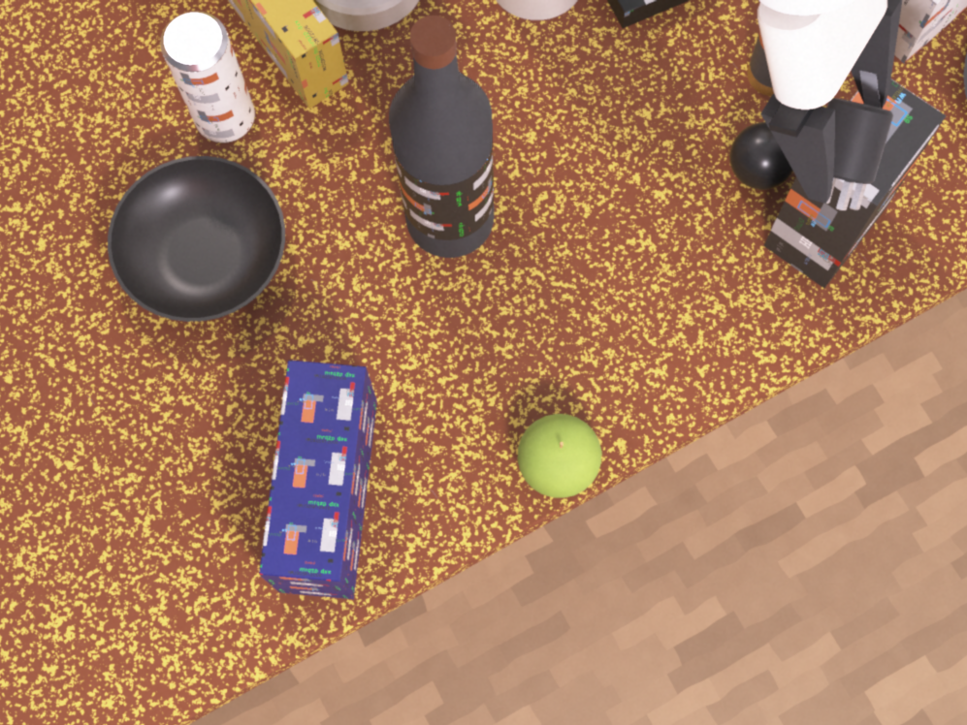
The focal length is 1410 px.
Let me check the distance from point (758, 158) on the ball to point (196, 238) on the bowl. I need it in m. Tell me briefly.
Around 0.48 metres, point to point.
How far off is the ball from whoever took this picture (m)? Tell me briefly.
1.173 metres from the camera.
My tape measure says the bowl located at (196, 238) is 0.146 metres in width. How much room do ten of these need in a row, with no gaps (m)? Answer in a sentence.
That would be 1.46 metres.
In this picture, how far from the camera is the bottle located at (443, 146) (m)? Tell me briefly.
1.01 metres.
